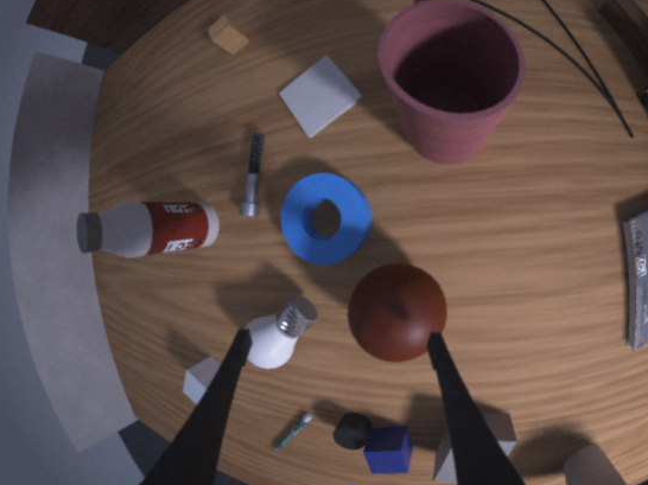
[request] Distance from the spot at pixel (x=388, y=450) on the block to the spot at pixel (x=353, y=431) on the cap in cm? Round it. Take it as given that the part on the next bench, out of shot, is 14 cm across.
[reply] 4
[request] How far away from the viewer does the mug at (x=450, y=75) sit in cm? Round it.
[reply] 15
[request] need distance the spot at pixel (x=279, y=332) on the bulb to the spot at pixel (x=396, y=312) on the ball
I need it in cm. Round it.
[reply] 10
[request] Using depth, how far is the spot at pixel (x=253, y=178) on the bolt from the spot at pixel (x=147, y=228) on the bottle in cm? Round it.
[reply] 10
